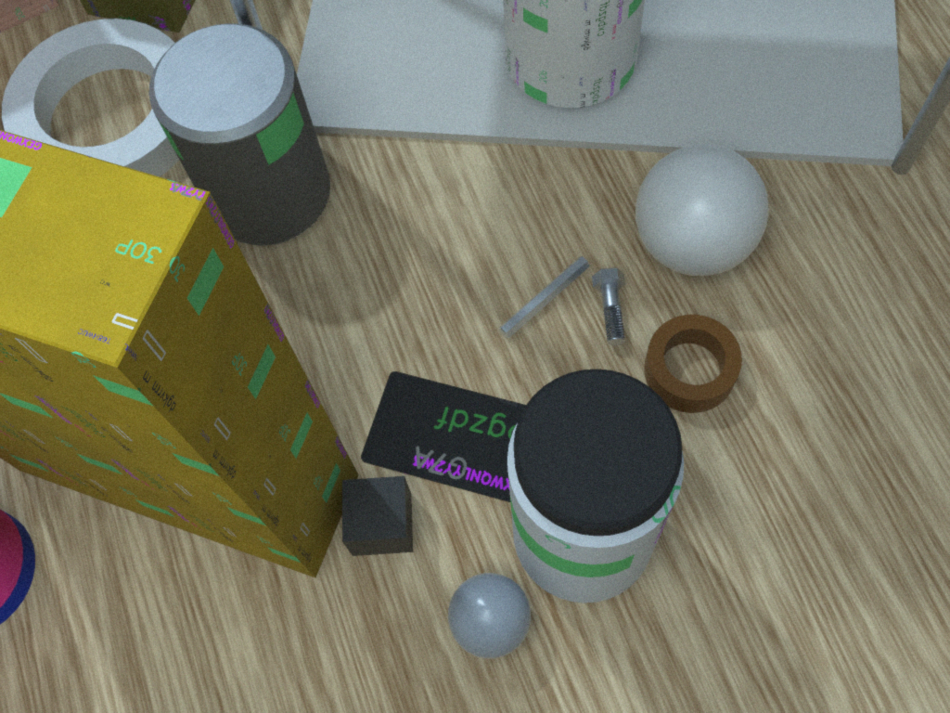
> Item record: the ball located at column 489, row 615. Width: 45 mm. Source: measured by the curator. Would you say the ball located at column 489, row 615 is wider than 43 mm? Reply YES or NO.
YES.
